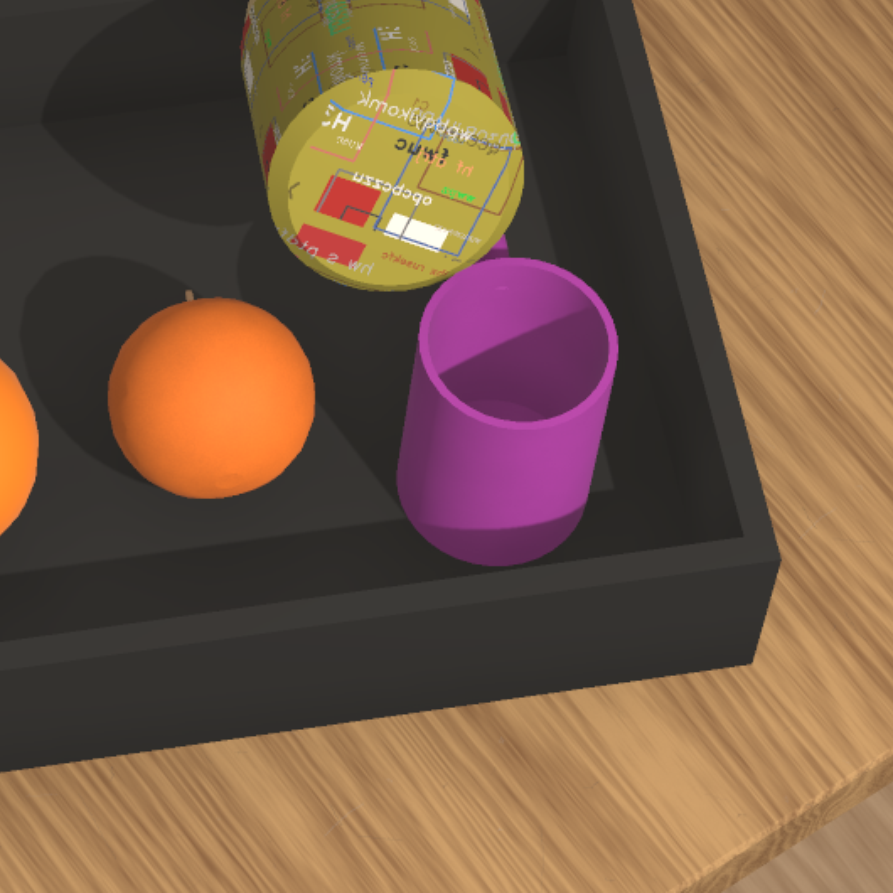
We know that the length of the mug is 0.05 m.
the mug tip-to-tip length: 0.05 m.
